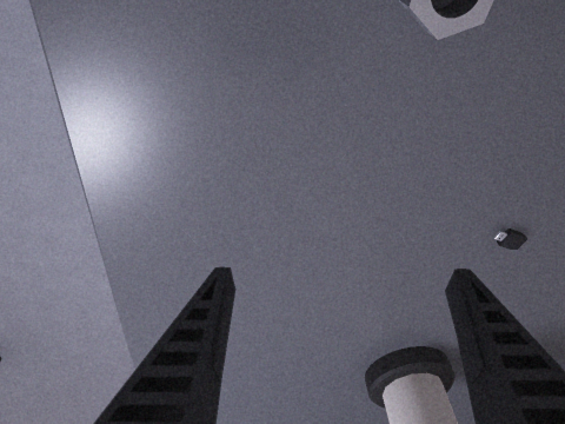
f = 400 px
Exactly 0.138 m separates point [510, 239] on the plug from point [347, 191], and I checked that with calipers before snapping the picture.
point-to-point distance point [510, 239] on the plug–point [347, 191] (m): 0.138
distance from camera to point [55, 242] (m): 1.211
